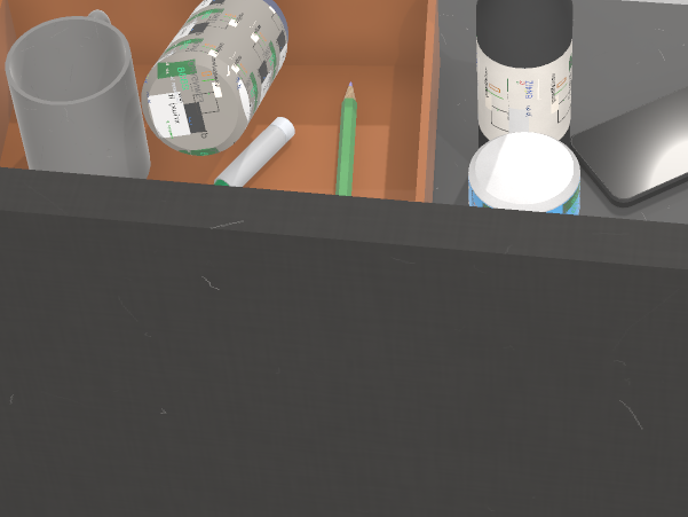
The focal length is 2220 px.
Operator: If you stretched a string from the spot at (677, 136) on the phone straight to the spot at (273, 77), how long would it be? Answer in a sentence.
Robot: Between the spot at (677, 136) on the phone and the spot at (273, 77), the distance is 0.9 feet.
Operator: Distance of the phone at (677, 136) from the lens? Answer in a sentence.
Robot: The distance between the lens and the phone at (677, 136) is 4.8 feet.
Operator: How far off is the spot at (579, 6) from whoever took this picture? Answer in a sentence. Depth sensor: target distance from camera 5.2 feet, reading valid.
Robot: Measured from the camera, the spot at (579, 6) is 5.2 feet away.
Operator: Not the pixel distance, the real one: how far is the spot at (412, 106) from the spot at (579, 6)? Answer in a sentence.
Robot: The 3D distance between the spot at (412, 106) and the spot at (579, 6) comes to 0.5 feet.
